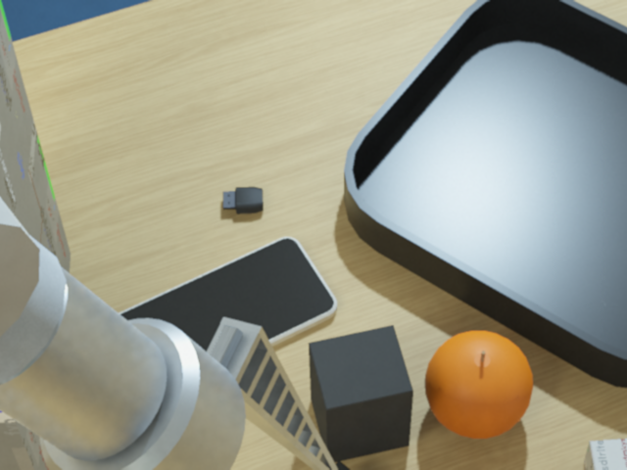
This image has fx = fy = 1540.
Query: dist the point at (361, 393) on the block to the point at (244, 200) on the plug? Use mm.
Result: 214 mm
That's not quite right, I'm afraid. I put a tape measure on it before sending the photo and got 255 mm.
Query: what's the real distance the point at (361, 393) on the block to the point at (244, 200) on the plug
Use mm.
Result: 255 mm
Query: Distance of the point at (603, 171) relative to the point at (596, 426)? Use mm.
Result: 241 mm
